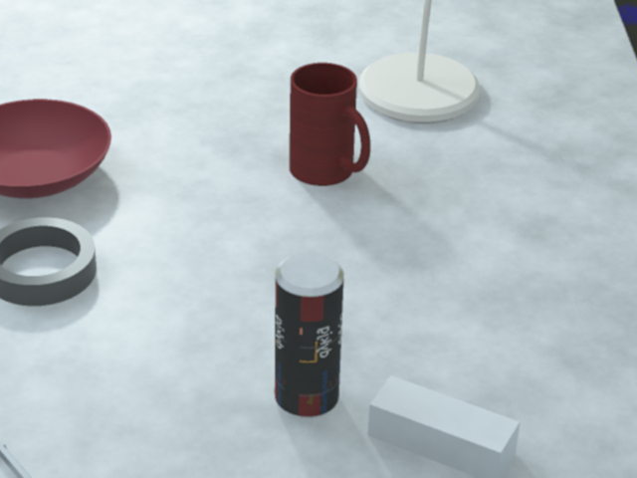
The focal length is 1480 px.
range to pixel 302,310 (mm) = 1125
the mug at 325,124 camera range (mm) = 1422
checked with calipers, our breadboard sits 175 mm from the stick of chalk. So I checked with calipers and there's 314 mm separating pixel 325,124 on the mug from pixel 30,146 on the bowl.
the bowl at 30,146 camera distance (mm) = 1512
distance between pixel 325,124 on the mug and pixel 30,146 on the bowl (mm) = 314
